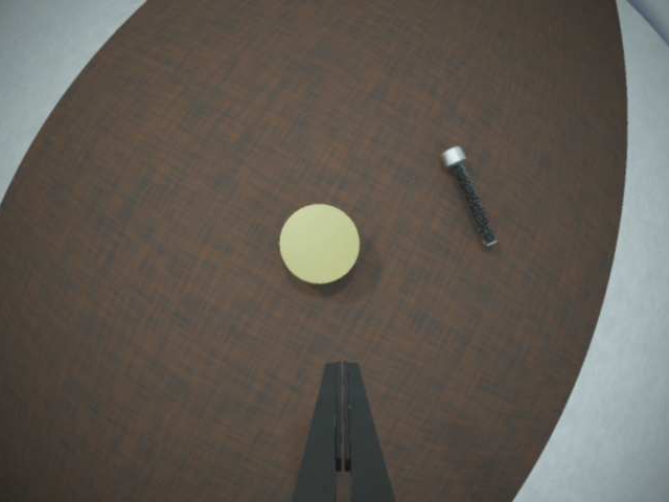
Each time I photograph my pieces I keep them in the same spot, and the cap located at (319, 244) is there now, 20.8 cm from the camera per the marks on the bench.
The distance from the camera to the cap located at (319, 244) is 20.8 cm.
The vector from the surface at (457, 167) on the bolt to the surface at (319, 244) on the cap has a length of 12.5 cm.
